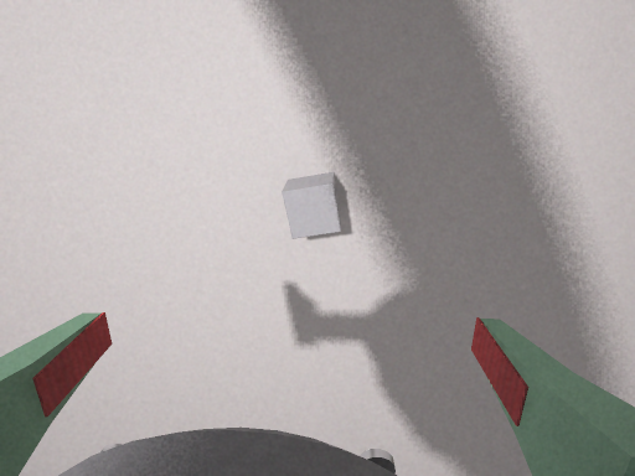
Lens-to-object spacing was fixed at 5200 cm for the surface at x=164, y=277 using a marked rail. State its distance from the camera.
It looks closer to 28.4 cm, so I'd double-check that 5200 cm.
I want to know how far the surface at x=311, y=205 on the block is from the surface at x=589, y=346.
About 25 cm apart.
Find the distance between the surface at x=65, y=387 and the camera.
Close to 9.2 cm.
